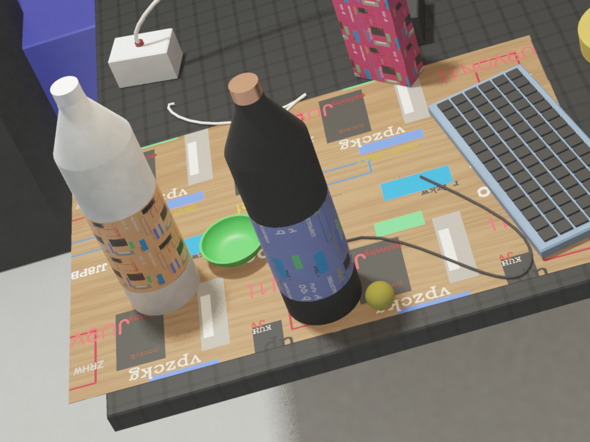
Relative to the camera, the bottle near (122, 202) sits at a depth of 4.6 ft.
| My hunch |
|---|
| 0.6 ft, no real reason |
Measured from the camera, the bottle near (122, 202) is 4.6 ft away.
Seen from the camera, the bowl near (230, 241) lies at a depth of 5.2 ft.
